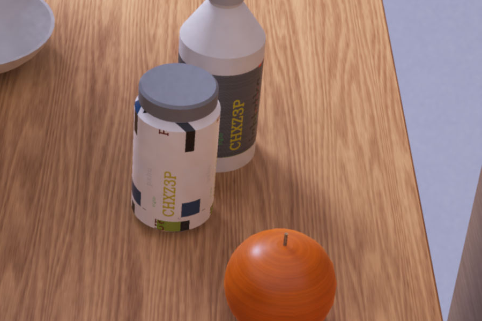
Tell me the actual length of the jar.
I'd say 12.8 cm.
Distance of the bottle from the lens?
Roughly 104.9 cm.
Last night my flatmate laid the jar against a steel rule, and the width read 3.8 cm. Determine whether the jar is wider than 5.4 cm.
No.
